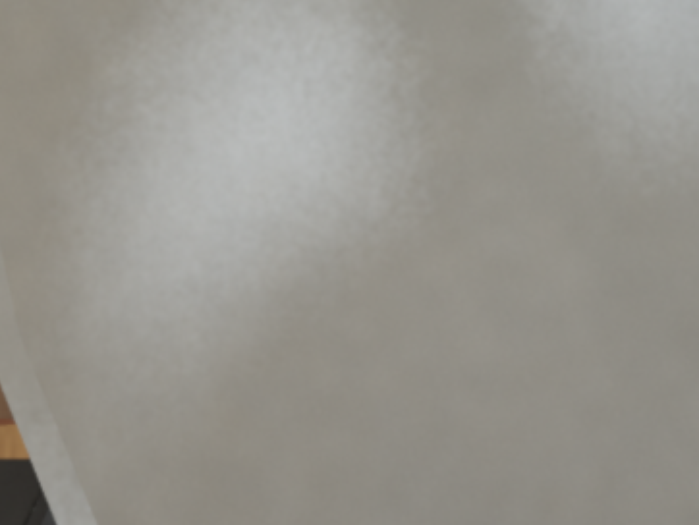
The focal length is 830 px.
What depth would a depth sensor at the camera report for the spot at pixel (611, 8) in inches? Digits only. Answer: 4.9
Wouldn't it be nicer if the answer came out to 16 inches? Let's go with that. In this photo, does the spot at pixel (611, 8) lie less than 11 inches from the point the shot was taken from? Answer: yes
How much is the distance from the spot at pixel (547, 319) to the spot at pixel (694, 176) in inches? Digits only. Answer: 1.2
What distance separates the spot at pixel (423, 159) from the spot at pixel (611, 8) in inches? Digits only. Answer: 1.4
